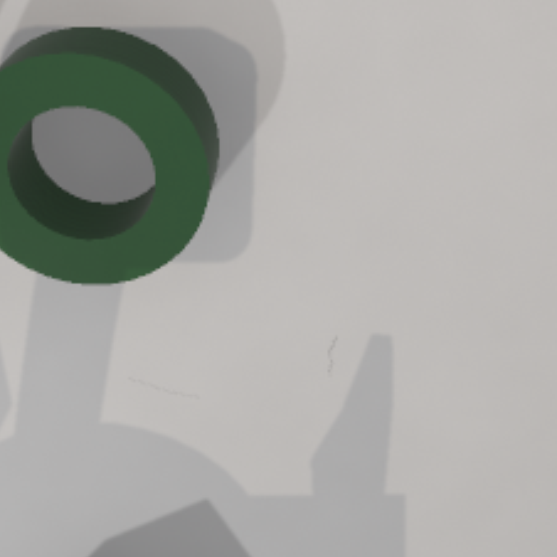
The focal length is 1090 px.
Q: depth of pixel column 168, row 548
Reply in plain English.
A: The camera sees pixel column 168, row 548 at a depth of 321 millimetres.
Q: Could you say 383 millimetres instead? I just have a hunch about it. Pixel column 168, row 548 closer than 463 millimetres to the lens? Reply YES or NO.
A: YES
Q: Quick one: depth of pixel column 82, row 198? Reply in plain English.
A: The z-distance from the camera to pixel column 82, row 198 is 267 millimetres.
